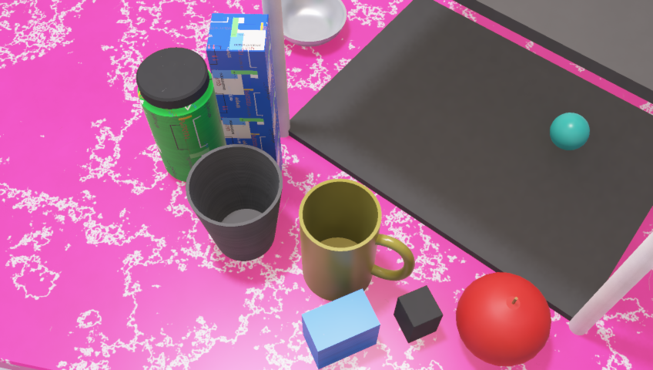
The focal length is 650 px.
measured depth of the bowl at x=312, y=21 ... 810 millimeters.
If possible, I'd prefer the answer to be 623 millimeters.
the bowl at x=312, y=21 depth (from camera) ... 810 millimeters.
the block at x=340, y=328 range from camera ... 552 millimeters.
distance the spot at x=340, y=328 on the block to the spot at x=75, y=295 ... 263 millimeters.
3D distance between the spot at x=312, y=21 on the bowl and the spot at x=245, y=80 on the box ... 308 millimeters.
